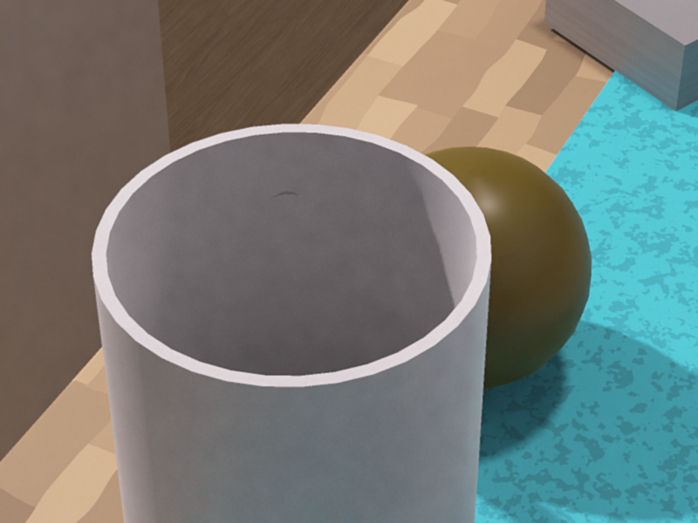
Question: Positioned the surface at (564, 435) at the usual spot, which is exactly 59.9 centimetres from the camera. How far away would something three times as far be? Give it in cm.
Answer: 179.7 centimetres

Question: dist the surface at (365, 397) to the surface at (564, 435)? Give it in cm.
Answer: 17.3 centimetres

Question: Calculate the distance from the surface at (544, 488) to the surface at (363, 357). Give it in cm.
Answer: 7.5 centimetres

